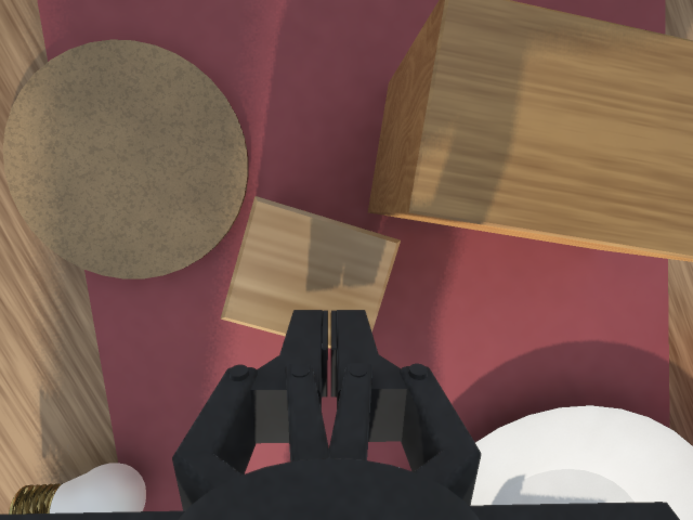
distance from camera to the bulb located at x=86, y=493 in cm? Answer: 18
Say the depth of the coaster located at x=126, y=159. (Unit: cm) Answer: 18.7
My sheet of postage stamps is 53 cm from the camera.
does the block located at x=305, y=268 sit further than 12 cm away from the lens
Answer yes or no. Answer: Yes
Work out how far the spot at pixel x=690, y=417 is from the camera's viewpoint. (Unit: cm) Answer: 23.1
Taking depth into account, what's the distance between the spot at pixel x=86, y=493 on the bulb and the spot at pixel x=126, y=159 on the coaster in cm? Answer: 14.3
